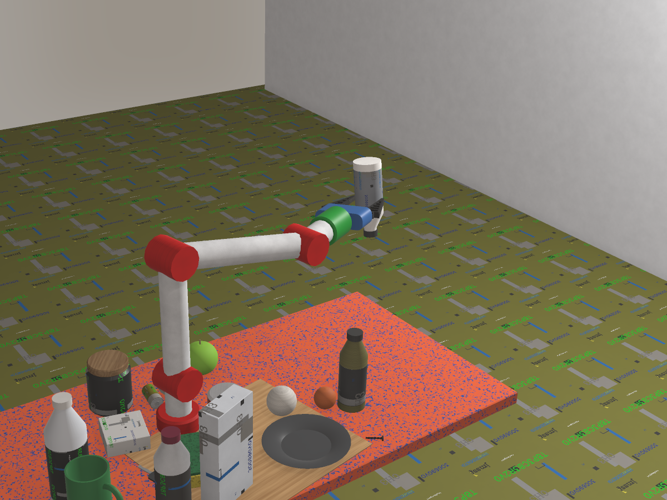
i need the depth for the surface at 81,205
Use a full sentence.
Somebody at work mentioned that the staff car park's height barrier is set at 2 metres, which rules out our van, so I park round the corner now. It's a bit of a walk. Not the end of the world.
Along the camera's viewing axis, the surface at 81,205 is 4.94 metres out.
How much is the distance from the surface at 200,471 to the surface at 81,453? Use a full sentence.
The 3D distance between the surface at 200,471 and the surface at 81,453 comes to 0.19 metres.
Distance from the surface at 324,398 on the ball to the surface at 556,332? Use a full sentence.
A straight line from the surface at 324,398 on the ball to the surface at 556,332 would be 2.34 metres long.
